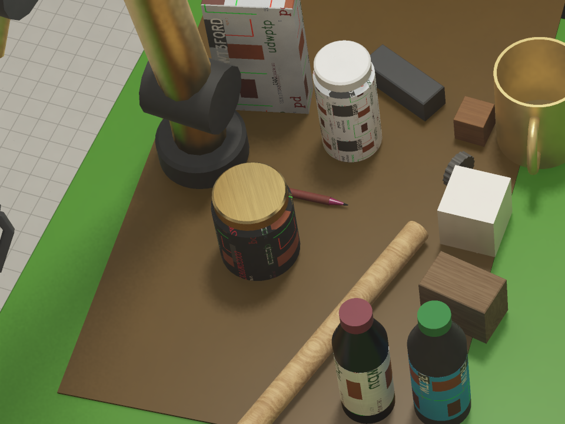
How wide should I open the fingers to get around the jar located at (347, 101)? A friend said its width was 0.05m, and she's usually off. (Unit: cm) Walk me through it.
Depth ≈ 230.4 cm
Edges: (316, 105), (377, 97)
Span in pixels = √((377 − 316)² + (105 − 97)²) = 62 px
Focal length ≈ 2340 px
Physical span = depth × span in pixels / focal length = 230.4 × 62 / 2340 = 6.1 cm
